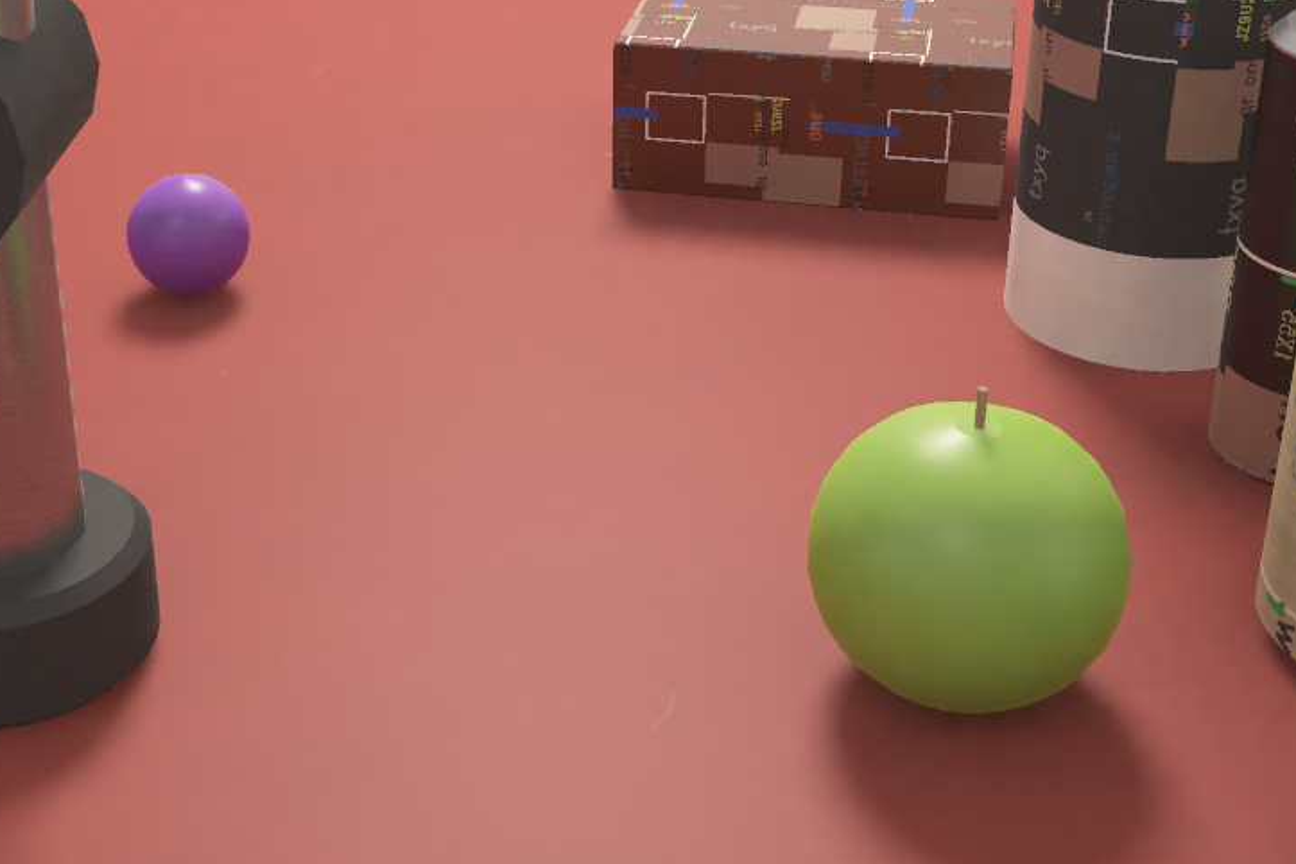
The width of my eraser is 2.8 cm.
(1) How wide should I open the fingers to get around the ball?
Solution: 4.1 cm
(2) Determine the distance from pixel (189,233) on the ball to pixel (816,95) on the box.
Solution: 24.3 cm
